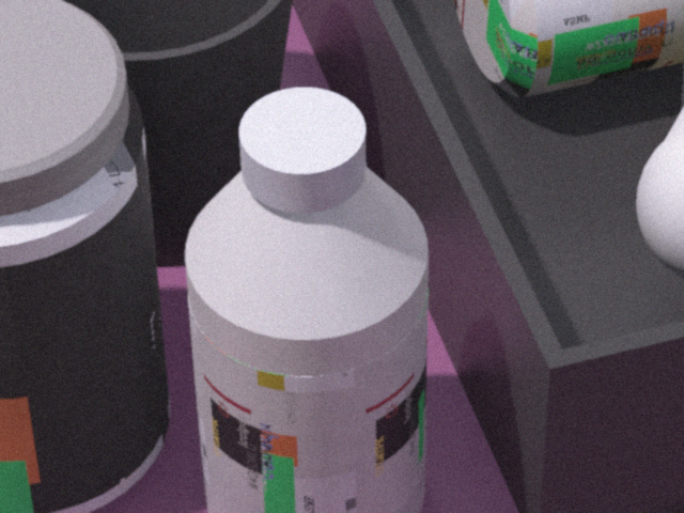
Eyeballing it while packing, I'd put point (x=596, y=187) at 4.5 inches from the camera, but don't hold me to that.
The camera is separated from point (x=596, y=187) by 31 inches.
